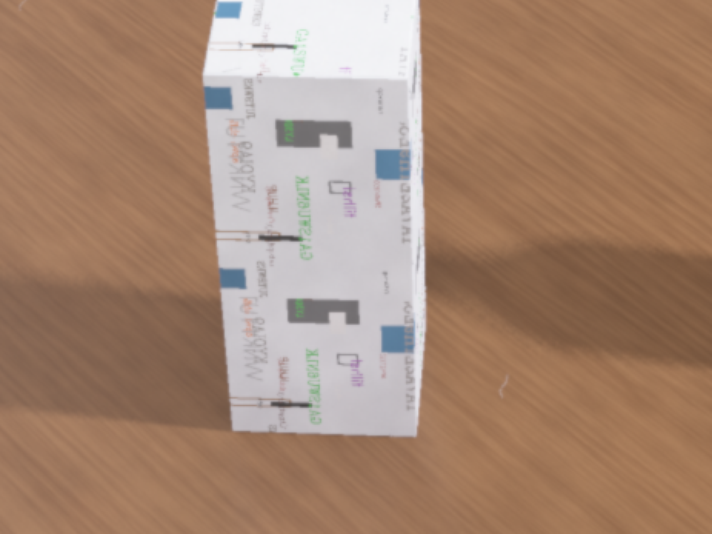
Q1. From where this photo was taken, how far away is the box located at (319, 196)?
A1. 1086 millimetres.

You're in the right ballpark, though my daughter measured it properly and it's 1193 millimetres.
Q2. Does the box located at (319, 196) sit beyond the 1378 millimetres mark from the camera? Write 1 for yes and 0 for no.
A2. 0

